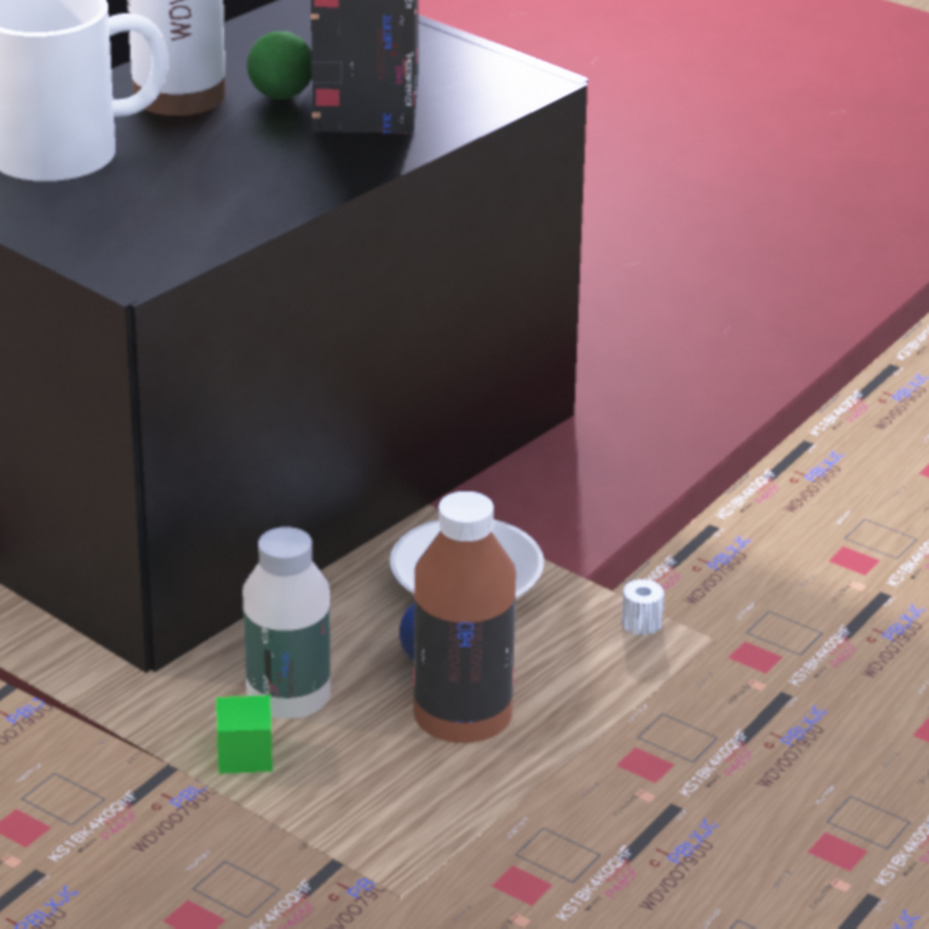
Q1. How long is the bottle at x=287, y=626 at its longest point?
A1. About 0.12 m

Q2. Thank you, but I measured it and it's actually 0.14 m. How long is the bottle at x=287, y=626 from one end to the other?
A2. 0.14 m

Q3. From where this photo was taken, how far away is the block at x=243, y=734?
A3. About 1.87 m

